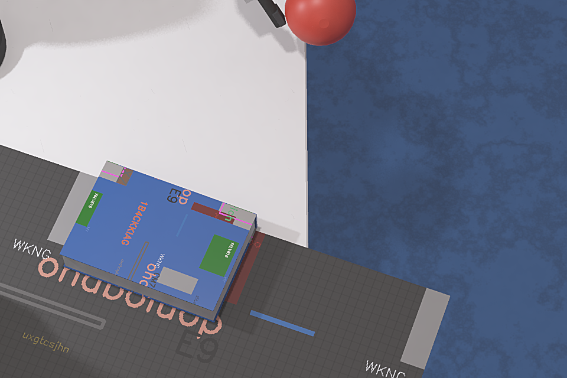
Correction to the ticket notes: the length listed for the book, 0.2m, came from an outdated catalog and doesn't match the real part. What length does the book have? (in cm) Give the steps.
Distance from the camera ≈ 172.0 cm
Edges: (81, 211), (238, 269)
Span in pixels = √((238 − 81)² + (269 − 211)²) = 167 px
Focal length ≈ 1630 px
Real span = distance from the camera × span in pixels ÷ focal length = 172.0 × 167 ÷ 1630 = 17.6 cm
